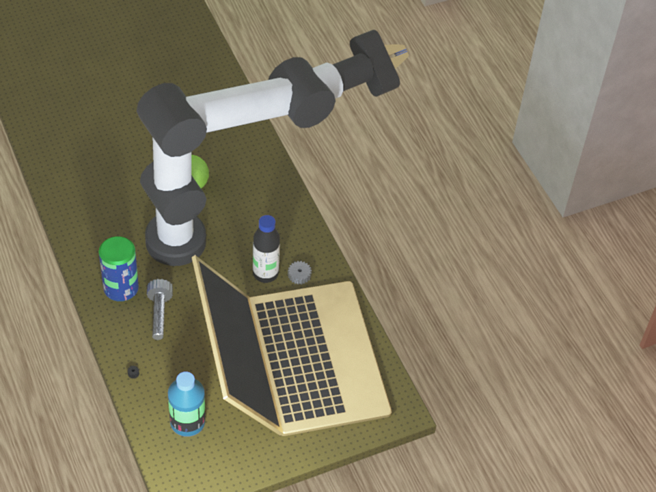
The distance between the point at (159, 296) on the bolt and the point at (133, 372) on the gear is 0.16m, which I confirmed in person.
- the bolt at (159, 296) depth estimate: 2.63m
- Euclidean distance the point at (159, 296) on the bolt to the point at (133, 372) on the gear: 0.16m
